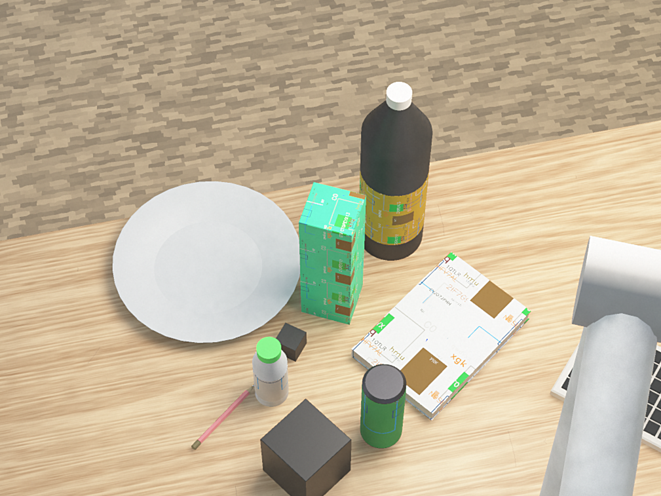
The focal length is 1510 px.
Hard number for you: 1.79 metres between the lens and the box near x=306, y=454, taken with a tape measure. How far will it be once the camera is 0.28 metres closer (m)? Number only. 1.51
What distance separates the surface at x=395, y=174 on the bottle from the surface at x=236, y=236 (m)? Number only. 0.29
